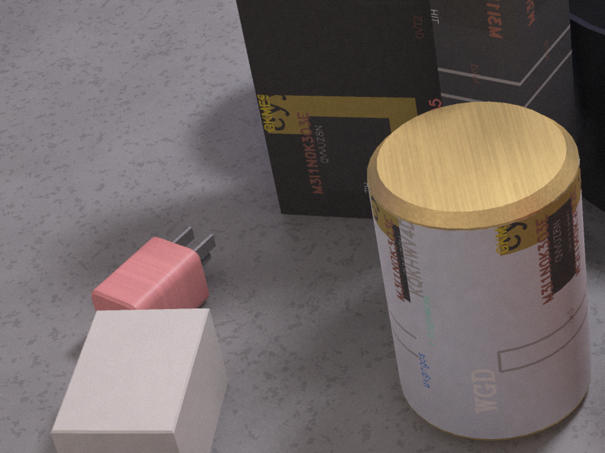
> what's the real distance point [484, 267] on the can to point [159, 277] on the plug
Approximately 0.172 m.
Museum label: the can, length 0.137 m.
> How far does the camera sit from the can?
Approximately 0.534 m.
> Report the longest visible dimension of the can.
0.137 m.
